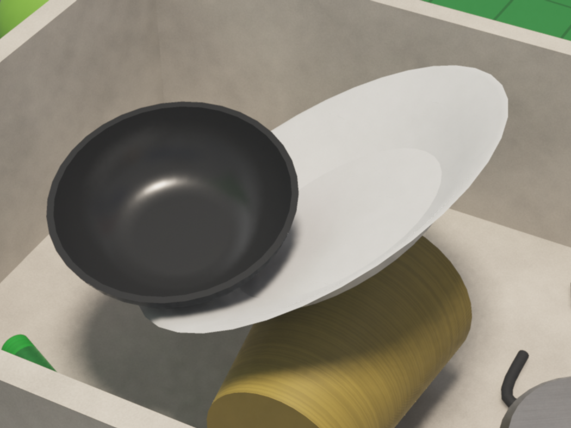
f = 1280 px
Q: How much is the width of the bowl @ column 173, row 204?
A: 0.106 metres or so.
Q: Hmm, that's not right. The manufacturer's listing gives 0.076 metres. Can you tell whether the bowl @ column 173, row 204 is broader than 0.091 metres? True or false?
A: false
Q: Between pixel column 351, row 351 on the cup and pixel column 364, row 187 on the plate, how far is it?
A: I get 0.061 metres.
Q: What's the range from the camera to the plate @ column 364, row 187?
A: It's 0.406 metres away.
